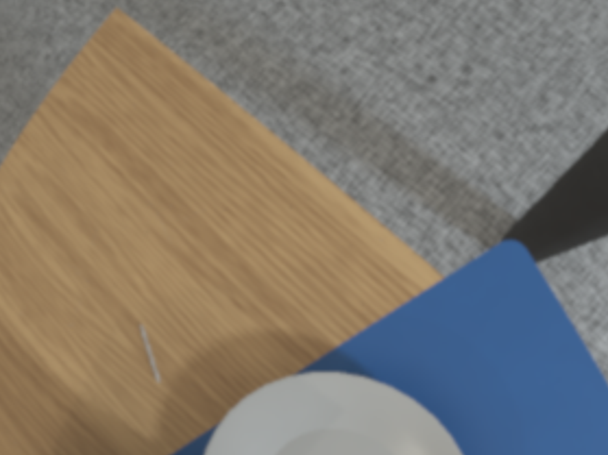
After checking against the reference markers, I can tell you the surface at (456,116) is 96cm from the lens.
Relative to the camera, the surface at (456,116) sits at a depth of 96cm.
